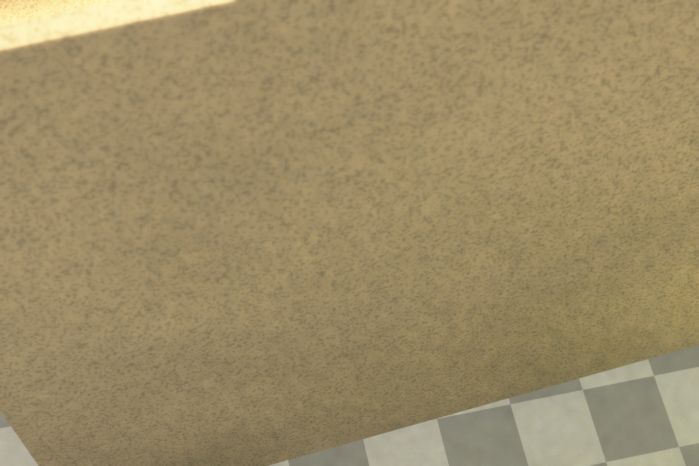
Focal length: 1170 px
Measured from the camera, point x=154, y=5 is 15.7 centimetres away.
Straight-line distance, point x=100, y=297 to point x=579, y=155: 9.6 centimetres.
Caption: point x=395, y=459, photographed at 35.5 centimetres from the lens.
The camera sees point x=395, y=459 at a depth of 35.5 centimetres.
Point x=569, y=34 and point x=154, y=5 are 7 centimetres apart.
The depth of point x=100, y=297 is 22.2 centimetres.
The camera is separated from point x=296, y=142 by 19.4 centimetres.
